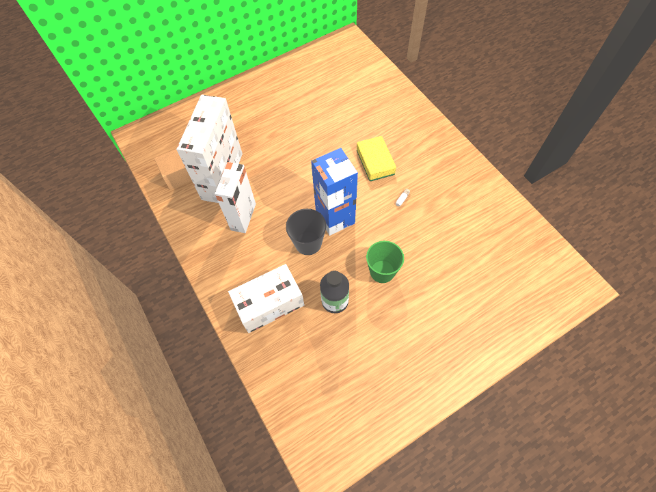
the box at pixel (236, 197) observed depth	38.7 in
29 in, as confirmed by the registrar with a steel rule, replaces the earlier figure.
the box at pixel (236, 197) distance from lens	29 in
